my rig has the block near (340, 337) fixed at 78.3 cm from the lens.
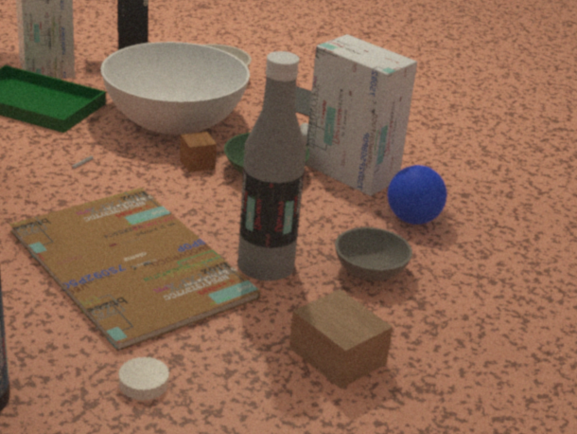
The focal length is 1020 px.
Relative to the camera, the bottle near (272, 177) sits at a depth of 85.1 cm.
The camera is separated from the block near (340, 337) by 78.3 cm.
